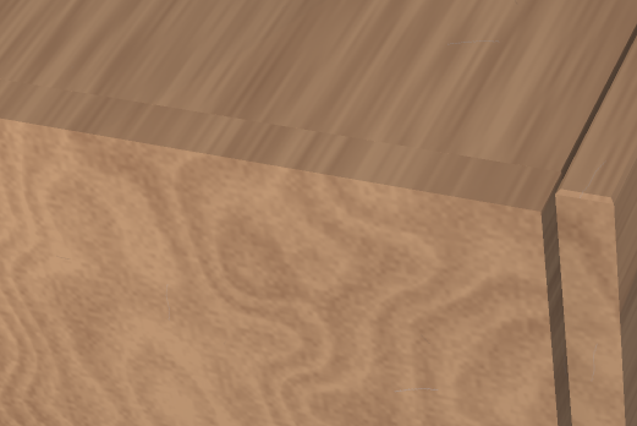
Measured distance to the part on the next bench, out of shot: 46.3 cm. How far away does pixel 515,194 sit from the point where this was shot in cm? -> 56 cm
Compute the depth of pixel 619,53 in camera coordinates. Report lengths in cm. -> 59.6 cm
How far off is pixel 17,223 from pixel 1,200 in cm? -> 0.8 cm
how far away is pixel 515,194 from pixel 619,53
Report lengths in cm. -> 5.7 cm
